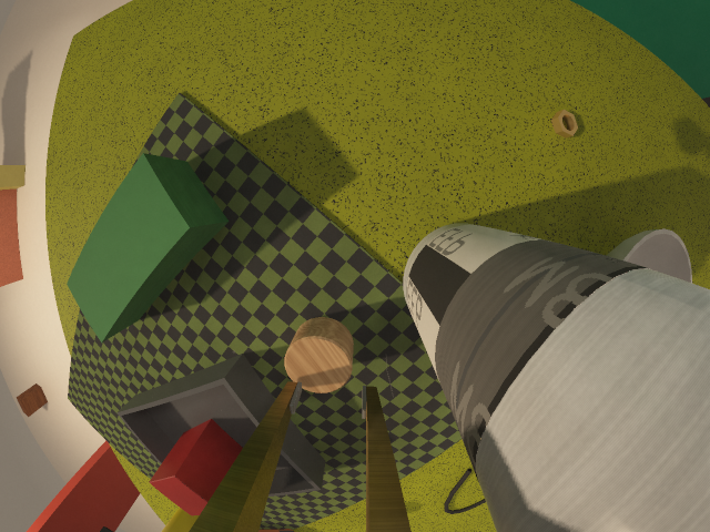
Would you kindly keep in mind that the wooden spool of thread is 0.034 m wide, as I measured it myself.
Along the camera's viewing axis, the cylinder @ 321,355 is 0.142 m out.
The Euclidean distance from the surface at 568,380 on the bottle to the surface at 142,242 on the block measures 0.166 m.
